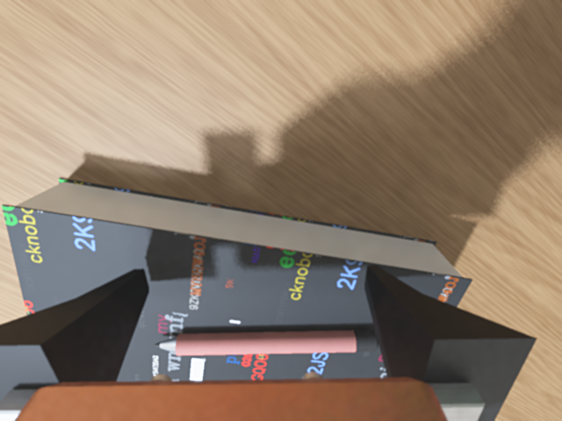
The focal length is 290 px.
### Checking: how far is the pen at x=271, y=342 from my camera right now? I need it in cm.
13.3 cm

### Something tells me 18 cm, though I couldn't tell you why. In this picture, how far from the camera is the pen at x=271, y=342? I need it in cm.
13.3 cm

